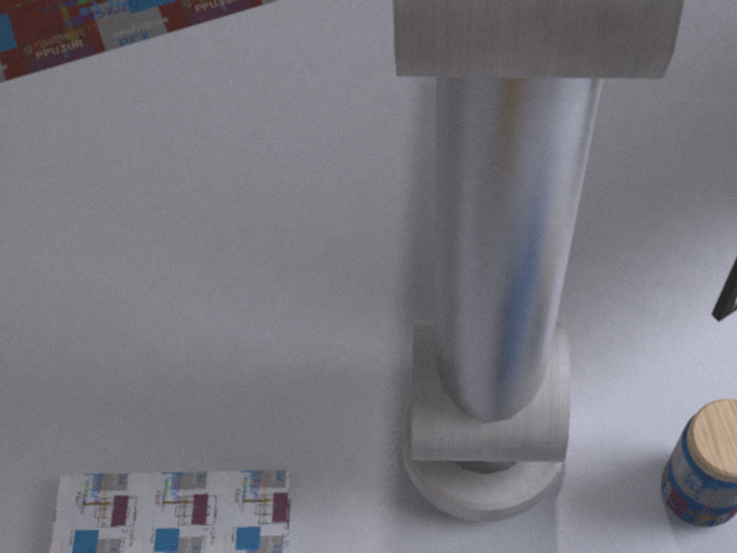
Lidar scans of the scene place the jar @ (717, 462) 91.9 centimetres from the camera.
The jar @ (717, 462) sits 91.9 centimetres from the camera.
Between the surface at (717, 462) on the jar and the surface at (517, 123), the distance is 45.5 centimetres.
